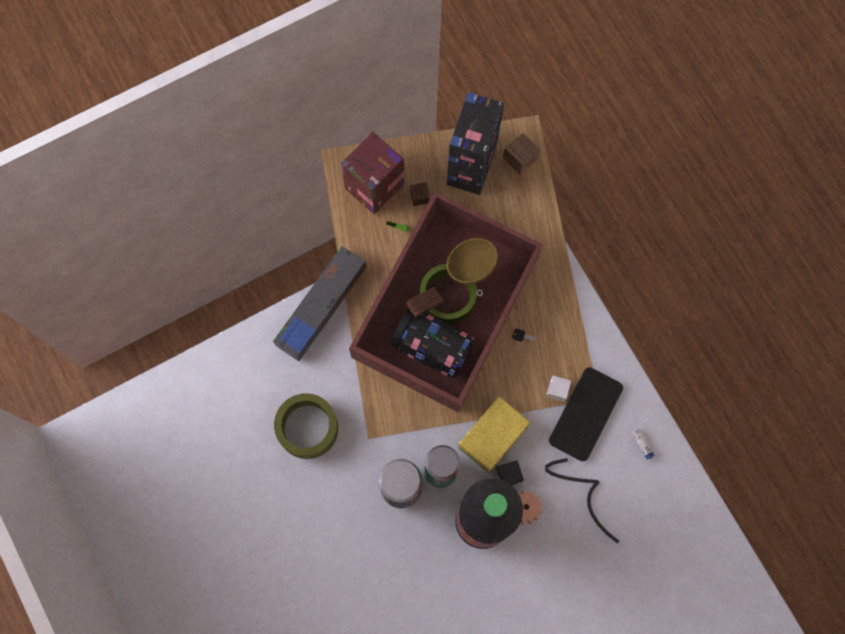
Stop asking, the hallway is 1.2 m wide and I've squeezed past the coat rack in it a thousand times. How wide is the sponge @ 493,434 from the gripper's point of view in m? 0.07
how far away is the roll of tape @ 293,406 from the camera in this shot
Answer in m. 1.86
